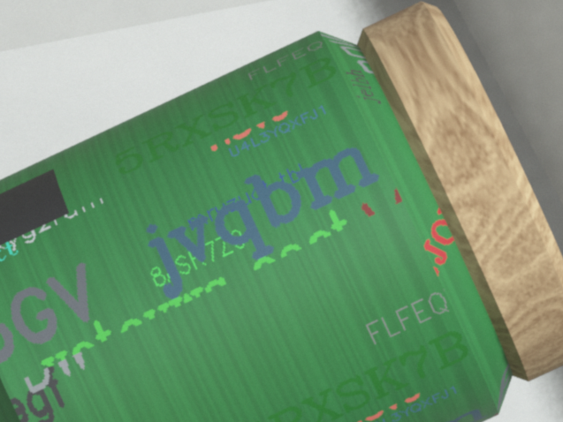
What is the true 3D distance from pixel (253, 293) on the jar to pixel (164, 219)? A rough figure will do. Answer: 2 centimetres
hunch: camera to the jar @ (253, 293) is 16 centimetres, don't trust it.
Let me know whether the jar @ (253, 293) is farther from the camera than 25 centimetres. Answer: Yep
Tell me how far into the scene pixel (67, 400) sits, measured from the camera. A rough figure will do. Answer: 59 centimetres
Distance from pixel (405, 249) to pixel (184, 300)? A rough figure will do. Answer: 4 centimetres
